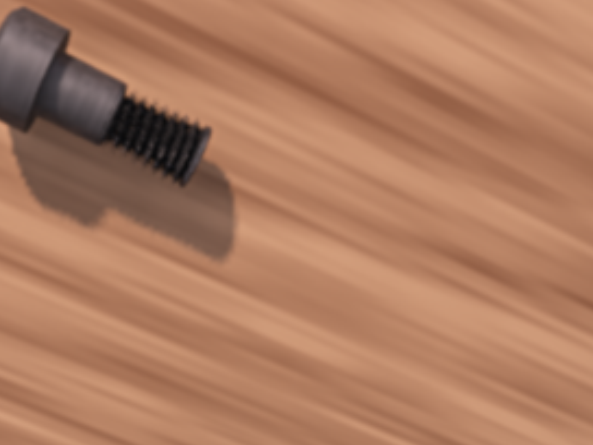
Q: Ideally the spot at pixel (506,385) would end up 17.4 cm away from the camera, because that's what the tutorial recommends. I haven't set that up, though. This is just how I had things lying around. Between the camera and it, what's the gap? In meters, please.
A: 0.137 meters
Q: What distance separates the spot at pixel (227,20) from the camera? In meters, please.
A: 0.113 meters
